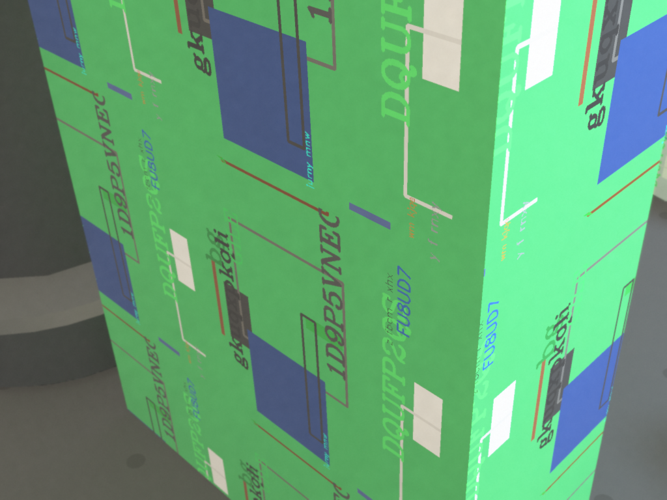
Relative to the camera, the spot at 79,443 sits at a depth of 322 mm.
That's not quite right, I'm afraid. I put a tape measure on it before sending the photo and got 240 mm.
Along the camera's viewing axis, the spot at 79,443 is 240 mm out.
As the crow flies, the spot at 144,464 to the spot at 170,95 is 117 mm.
